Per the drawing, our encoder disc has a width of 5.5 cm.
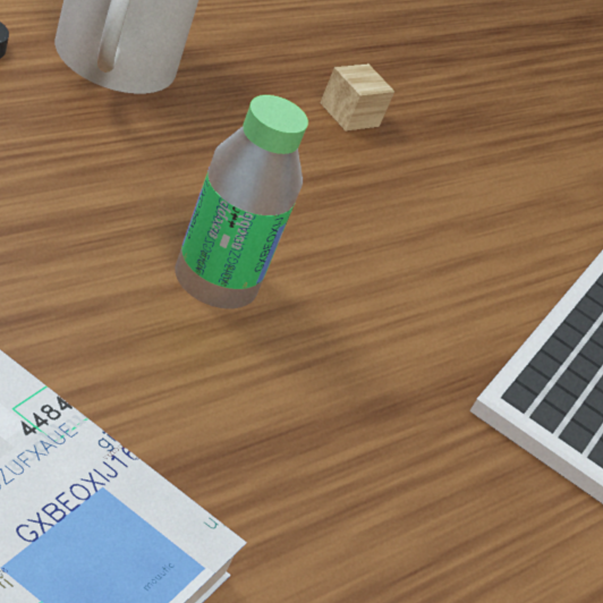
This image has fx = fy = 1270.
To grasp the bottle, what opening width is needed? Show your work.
Distance from the camera ≈ 65.2 cm
Edges: (203, 186), (288, 217)
Apparent span = √((288 − 203)² + (217 − 186)²) = 90 px
Actual span = distance from the camera × apparent span / focal length = 65.2 × 90 / 1270 = 4.6 cm
